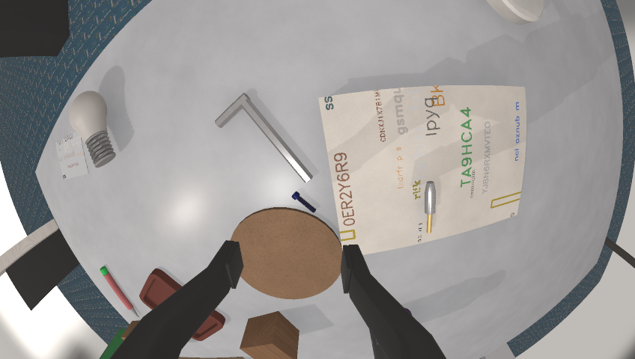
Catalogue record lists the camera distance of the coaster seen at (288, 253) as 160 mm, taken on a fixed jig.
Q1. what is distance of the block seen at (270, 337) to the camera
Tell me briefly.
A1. 158 mm.

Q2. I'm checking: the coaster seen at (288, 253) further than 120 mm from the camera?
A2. yes

